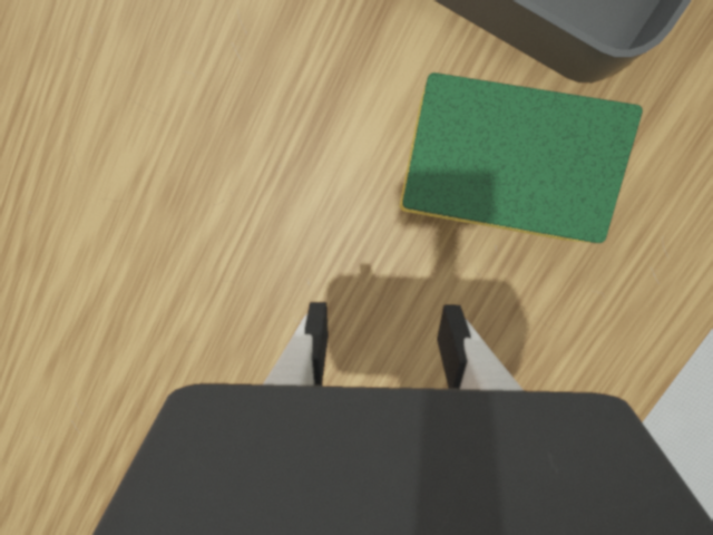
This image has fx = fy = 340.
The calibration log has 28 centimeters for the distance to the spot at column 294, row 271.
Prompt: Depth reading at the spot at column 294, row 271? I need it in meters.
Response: 0.28 metres

